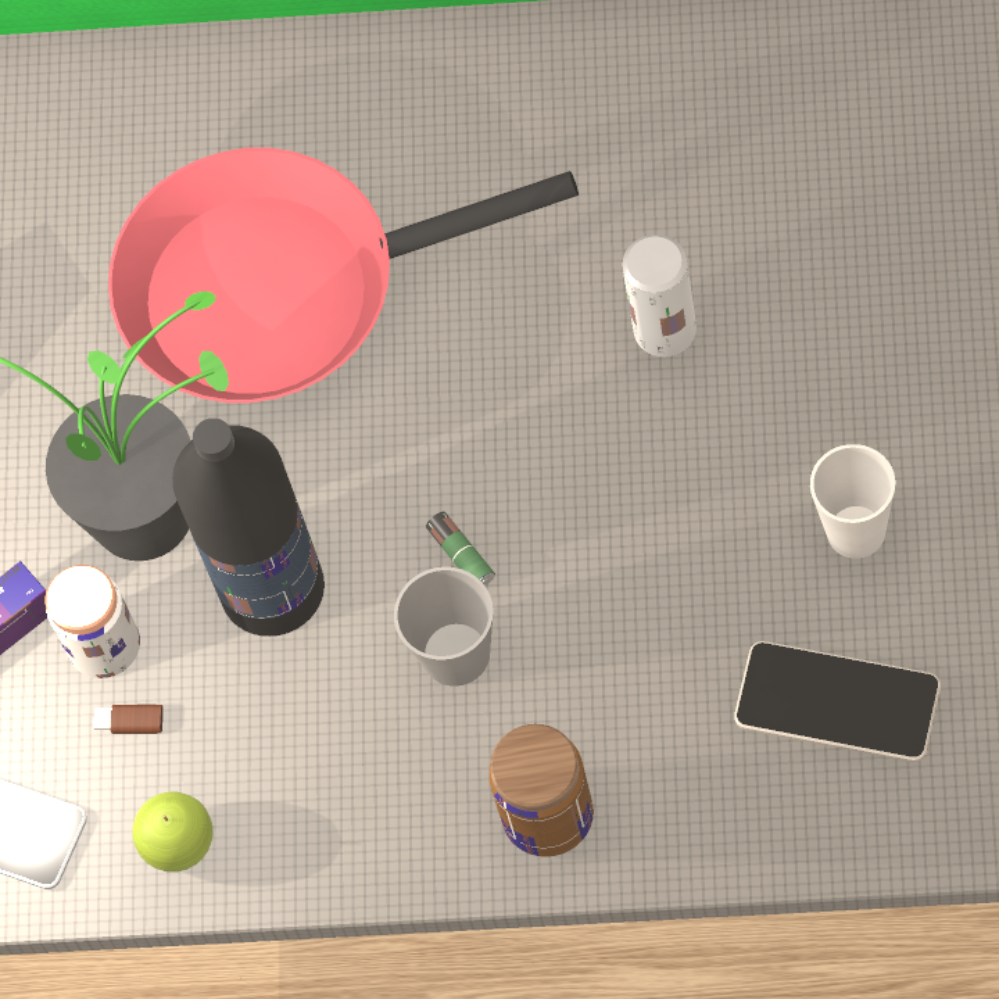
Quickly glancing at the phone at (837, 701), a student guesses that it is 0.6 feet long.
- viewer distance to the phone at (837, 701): 11.9 feet.
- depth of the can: 12 feet.
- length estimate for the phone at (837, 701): 0.5 feet.
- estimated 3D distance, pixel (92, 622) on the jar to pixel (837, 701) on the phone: 2 feet.
